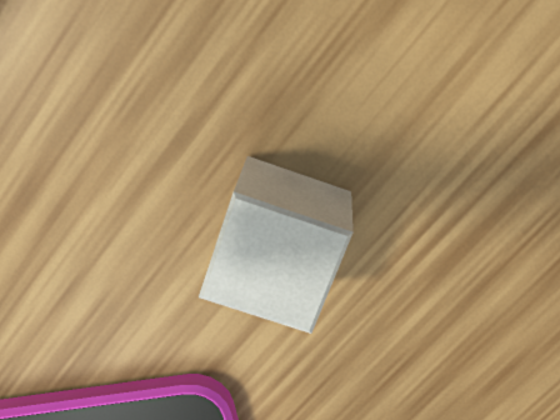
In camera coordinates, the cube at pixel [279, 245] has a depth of 15.8 centimetres.
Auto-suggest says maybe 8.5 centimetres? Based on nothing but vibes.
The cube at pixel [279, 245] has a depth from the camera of 15.8 centimetres.
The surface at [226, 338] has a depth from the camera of 19.9 centimetres.
